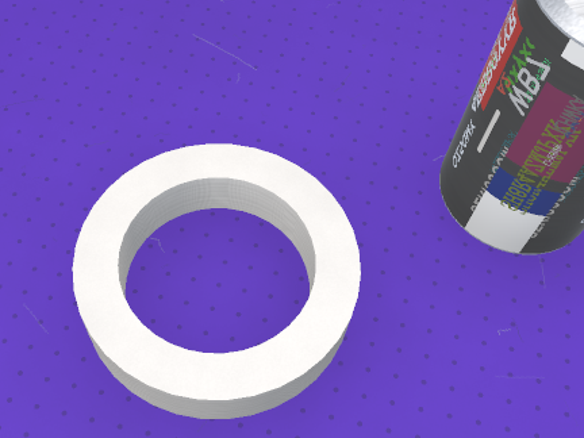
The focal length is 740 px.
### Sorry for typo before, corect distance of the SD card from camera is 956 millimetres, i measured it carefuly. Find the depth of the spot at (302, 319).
274 millimetres

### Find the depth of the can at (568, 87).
239 millimetres

